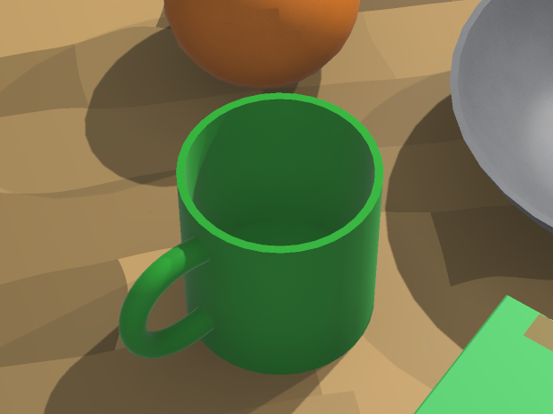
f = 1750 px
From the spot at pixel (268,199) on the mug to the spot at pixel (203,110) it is 70 mm.
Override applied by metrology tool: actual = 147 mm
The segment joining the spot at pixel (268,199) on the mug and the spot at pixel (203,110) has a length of 147 mm.
